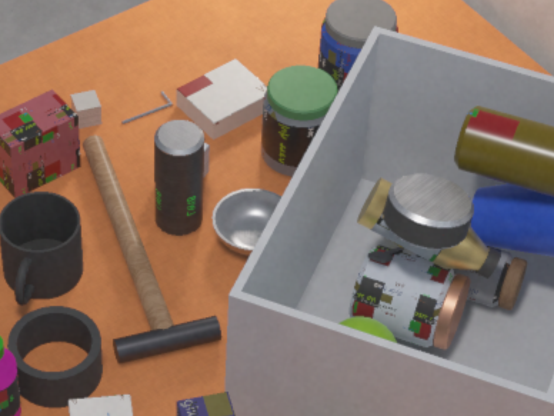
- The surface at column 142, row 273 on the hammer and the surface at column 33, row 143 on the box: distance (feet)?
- 0.6 ft
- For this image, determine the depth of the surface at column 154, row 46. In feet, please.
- 6.7 ft
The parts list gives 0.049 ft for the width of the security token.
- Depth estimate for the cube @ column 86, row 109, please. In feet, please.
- 6.3 ft
